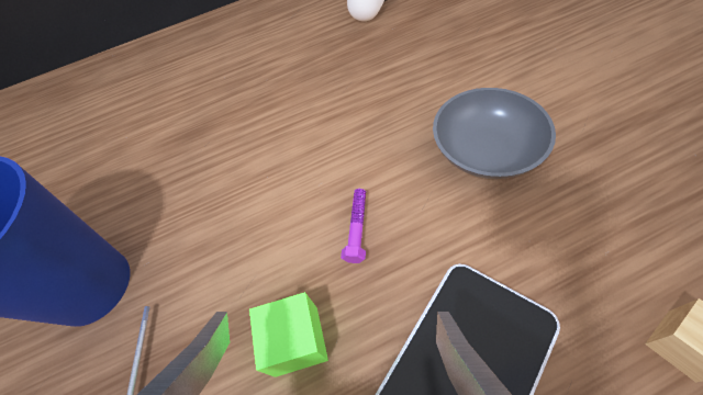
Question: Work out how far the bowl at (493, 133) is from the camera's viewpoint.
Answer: 315 mm

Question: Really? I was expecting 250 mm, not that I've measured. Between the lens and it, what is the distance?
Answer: 315 mm

